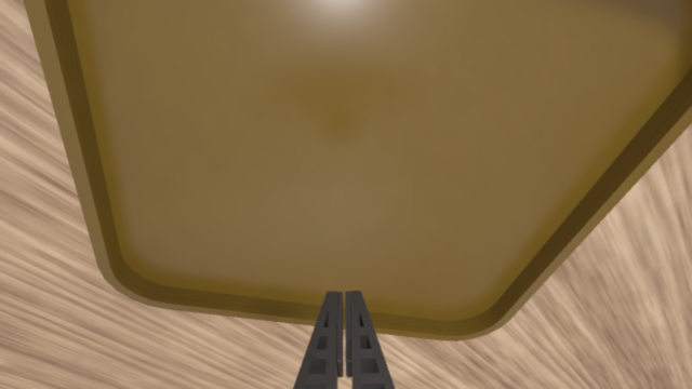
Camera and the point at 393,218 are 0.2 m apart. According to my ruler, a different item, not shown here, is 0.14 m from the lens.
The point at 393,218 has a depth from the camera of 0.2 m.
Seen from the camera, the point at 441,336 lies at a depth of 0.25 m.
